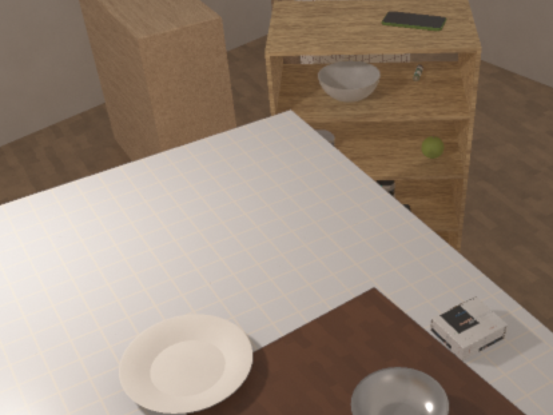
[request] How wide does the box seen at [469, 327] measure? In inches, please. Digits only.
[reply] 4
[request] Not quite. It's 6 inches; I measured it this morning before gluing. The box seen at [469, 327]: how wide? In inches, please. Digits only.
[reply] 6
